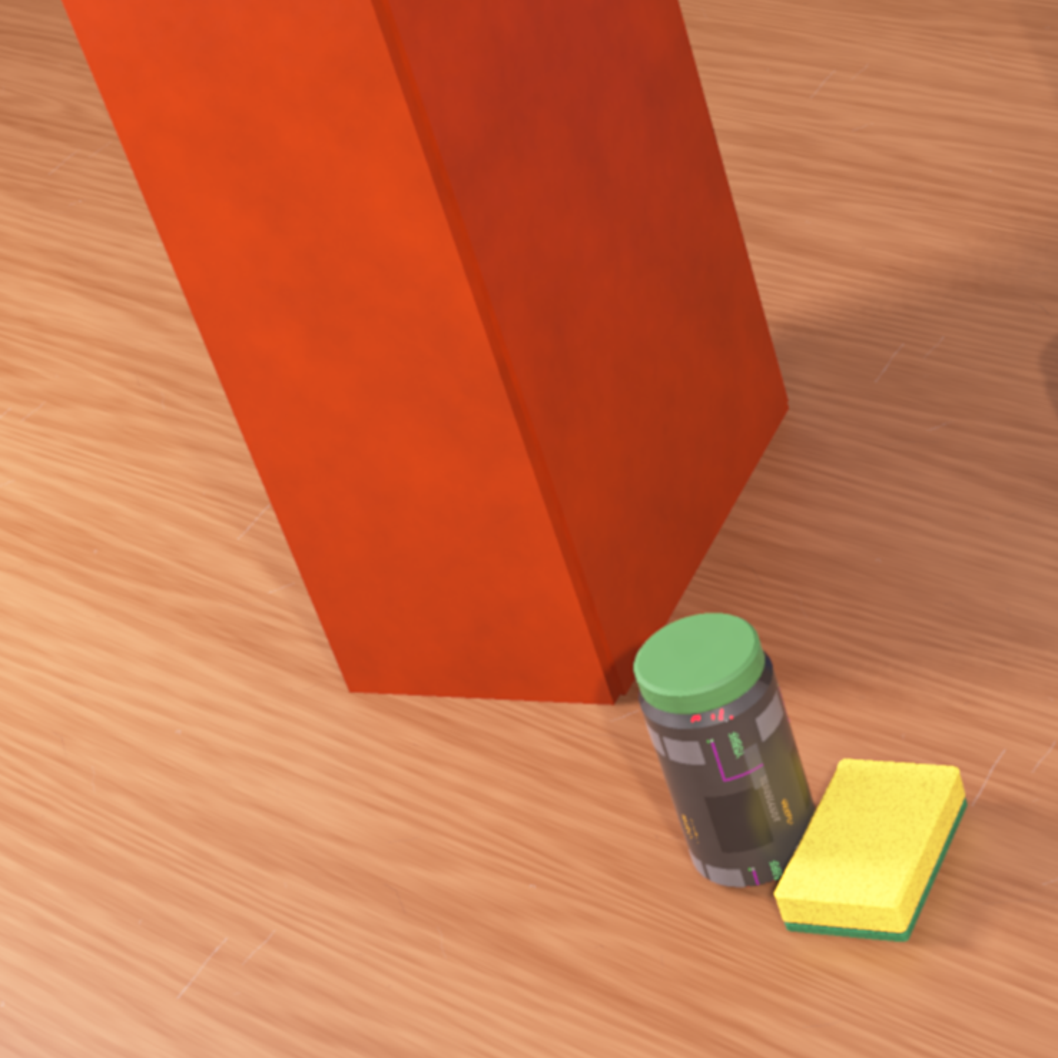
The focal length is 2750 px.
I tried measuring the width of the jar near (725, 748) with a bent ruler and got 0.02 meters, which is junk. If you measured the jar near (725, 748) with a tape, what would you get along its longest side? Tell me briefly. 0.14 meters, roughly.
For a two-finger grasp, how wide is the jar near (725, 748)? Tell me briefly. 0.06 meters wide.
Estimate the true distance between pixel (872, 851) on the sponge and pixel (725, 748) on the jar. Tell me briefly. Roughly 0.09 meters.
